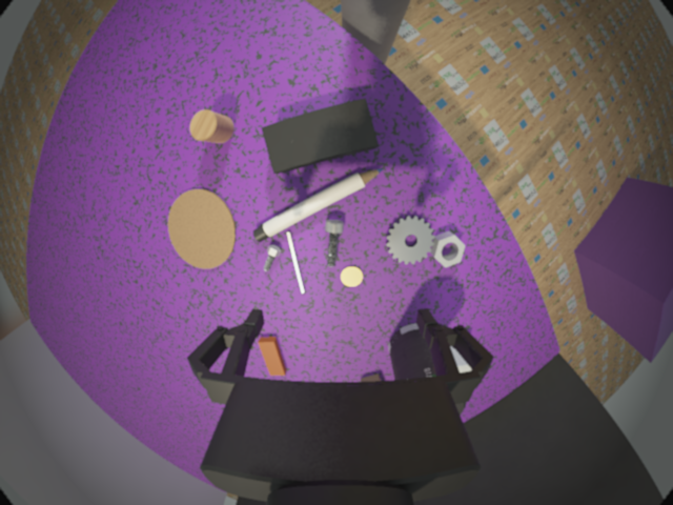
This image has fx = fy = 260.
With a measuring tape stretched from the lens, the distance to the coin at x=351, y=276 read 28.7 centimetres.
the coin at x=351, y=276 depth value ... 28.7 centimetres.
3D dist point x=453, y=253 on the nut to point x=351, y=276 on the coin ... 12 centimetres.
